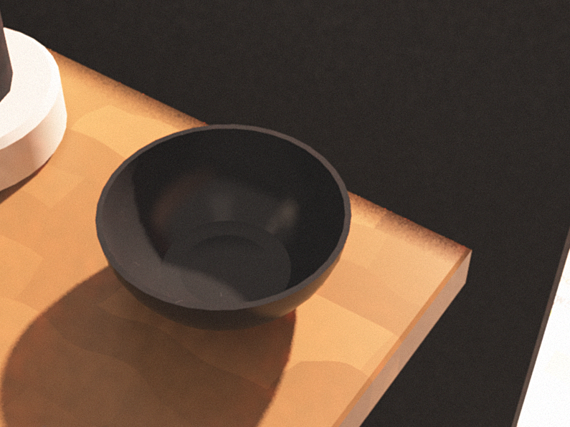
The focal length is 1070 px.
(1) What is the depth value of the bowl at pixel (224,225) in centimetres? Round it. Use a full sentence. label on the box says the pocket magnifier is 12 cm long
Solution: The bowl at pixel (224,225) has a depth from the camera of 55 cm.
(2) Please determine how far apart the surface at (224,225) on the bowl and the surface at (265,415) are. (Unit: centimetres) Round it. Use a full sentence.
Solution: In the real scene, the surface at (224,225) on the bowl and the surface at (265,415) are separated by 11 cm, point to point.
